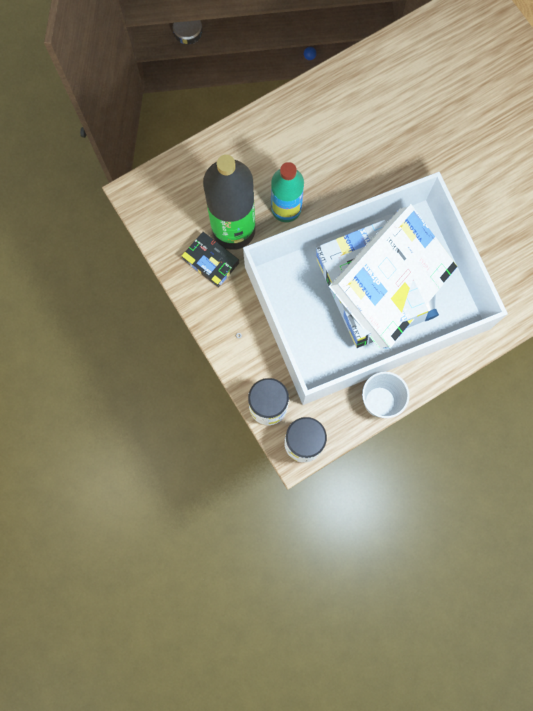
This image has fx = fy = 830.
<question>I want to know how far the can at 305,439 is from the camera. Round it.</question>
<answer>It's about 1.5 m away.</answer>
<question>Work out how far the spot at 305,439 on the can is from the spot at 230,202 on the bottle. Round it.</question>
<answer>roughly 0.4 m</answer>
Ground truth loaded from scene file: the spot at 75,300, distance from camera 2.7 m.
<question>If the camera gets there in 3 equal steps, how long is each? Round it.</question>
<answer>It works out to 0.9 m.</answer>
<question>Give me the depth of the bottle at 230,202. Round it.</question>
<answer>The depth is 1.6 m.</answer>
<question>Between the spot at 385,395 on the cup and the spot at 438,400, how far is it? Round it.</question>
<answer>Straight line: 0.9 m.</answer>
